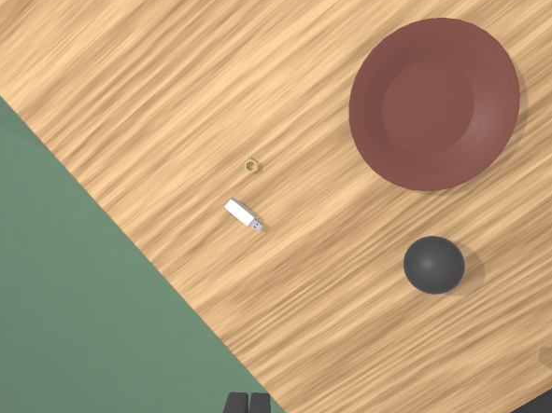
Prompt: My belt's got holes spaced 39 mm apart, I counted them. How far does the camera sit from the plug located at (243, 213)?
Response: 427 mm

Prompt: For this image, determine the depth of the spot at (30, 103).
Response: 424 mm

